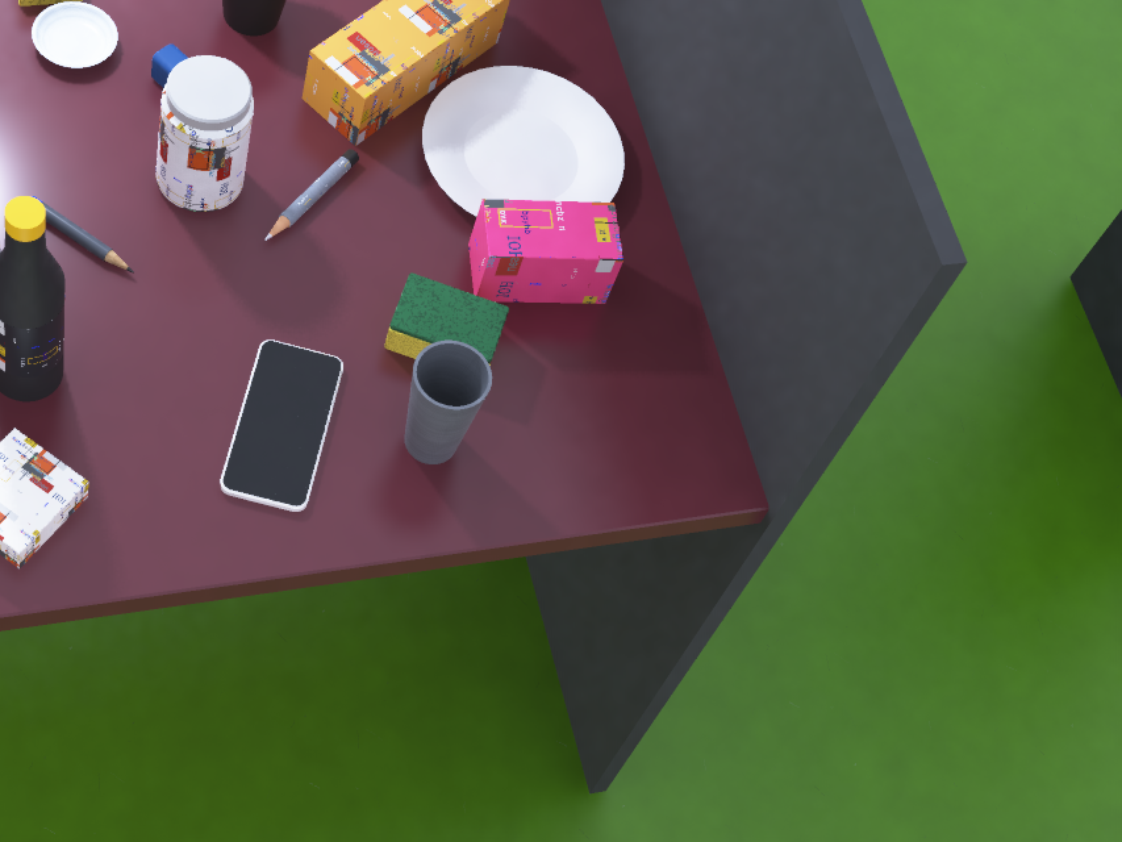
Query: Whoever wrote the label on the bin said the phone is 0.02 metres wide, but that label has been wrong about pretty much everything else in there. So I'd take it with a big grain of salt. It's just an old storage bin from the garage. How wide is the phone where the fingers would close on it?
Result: 0.07 metres
